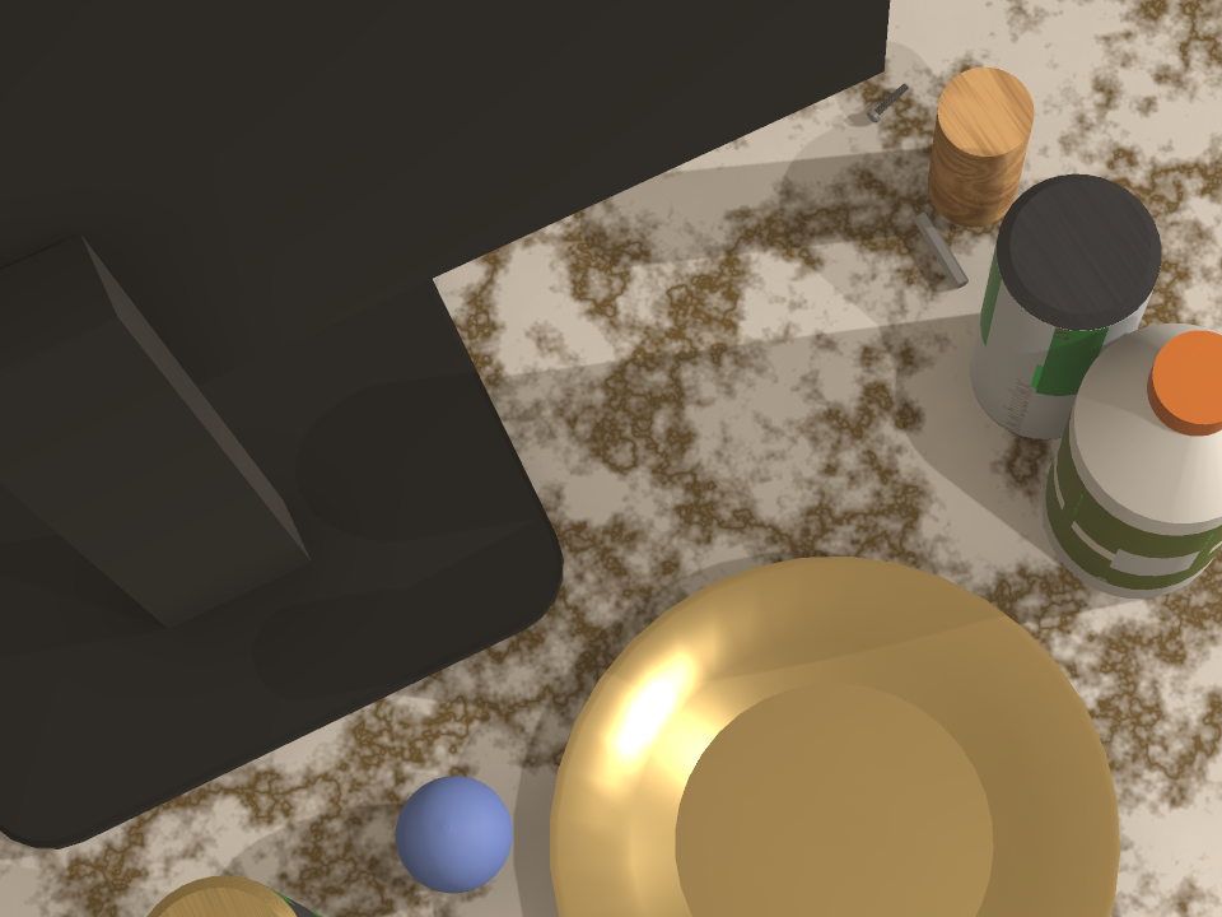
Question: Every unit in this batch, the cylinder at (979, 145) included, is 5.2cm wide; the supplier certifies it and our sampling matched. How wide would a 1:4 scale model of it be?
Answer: 1.3cm.

